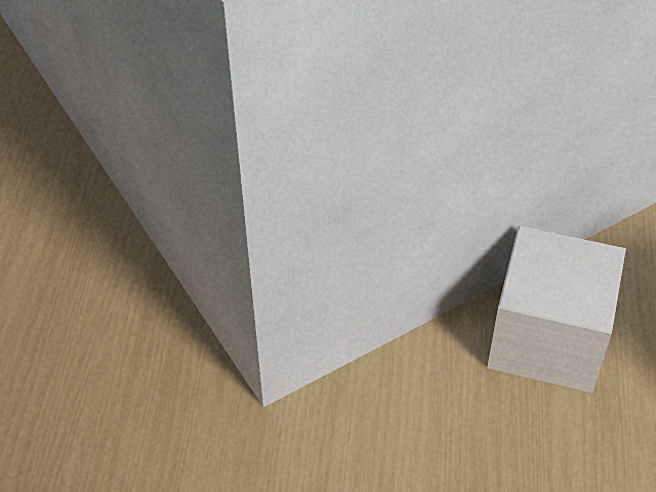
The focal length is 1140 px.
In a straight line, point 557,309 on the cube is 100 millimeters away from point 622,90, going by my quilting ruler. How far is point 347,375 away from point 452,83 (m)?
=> Roughly 0.161 meters
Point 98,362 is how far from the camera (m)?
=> Roughly 0.535 meters
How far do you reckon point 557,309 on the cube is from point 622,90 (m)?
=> 0.1 meters
